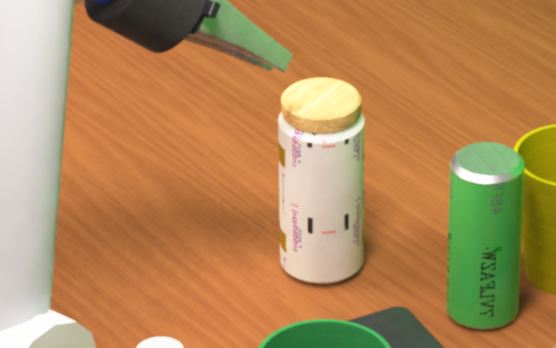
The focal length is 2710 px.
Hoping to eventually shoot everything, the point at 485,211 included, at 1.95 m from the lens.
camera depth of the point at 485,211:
1.91 m.
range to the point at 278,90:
2.26 m.
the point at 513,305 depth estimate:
1.97 m.
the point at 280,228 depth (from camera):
2.02 m.
